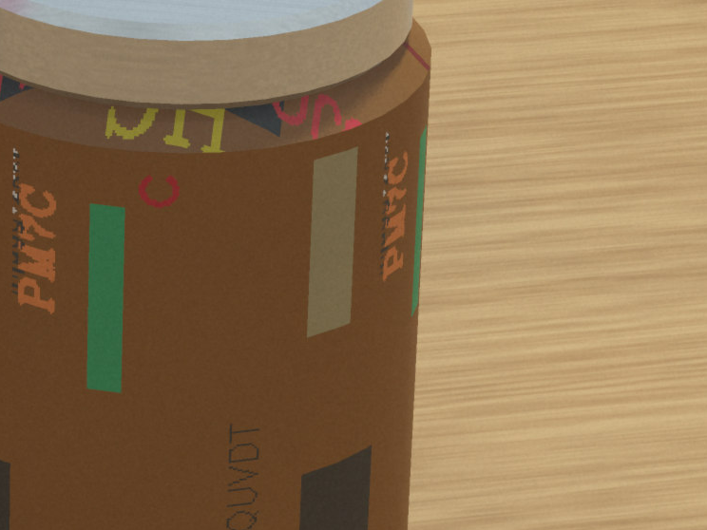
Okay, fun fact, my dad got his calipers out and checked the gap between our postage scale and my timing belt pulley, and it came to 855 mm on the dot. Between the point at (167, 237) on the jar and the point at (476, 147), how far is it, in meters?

About 0.295 m

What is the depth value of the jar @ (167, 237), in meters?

About 0.781 m

